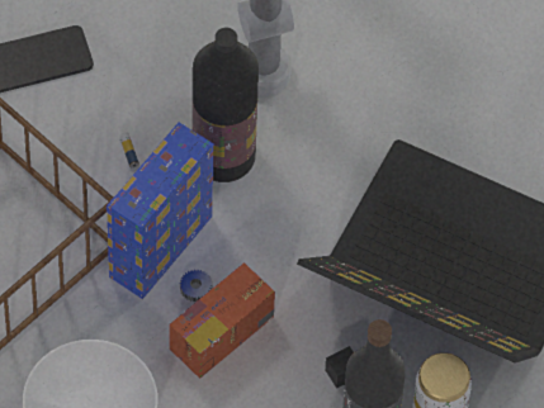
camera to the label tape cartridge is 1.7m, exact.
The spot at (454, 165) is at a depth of 5.22m.
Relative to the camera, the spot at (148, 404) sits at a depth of 5m.
